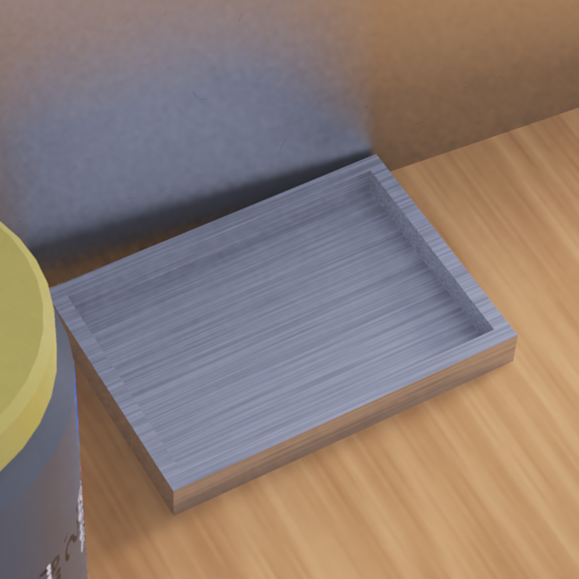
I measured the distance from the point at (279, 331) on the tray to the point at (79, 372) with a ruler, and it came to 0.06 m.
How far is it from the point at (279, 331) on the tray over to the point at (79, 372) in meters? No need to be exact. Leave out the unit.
0.06
